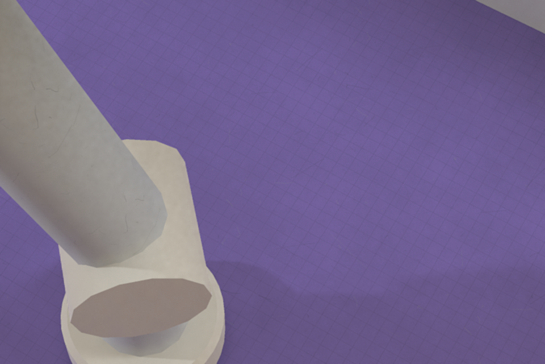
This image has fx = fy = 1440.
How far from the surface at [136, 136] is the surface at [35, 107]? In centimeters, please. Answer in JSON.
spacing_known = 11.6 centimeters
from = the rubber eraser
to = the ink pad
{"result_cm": 35.4}

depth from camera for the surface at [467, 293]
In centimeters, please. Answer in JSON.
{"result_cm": 88.3}

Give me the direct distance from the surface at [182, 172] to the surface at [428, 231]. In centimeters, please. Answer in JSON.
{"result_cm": 21.1}

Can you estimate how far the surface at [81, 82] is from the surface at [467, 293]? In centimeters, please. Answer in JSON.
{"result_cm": 28.6}

